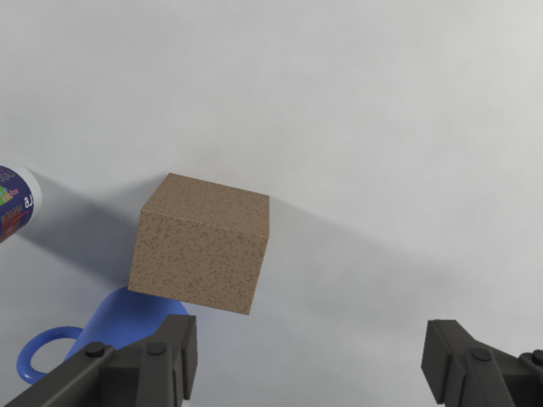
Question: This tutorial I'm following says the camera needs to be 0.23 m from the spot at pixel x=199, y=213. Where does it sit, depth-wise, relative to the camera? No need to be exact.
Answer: ~0.32 m.

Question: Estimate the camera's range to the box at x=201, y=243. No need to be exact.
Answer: ~0.31 m.

